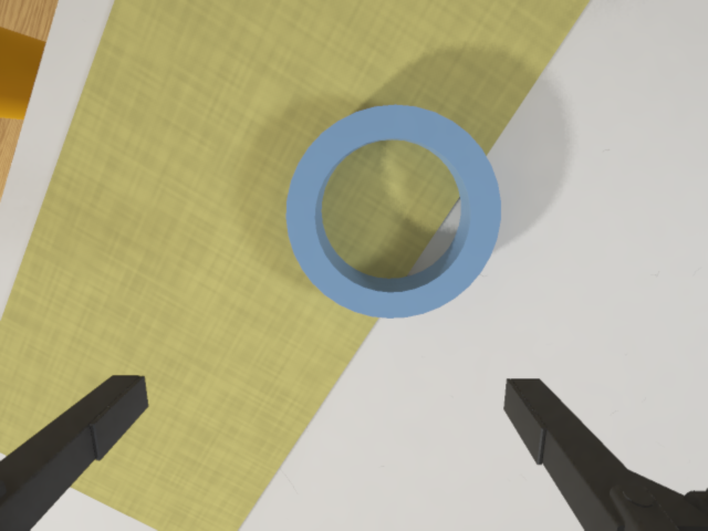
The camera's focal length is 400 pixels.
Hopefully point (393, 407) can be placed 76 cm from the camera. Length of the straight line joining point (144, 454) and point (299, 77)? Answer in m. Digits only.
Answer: 0.261
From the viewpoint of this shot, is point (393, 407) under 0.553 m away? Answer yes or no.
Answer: Yes.
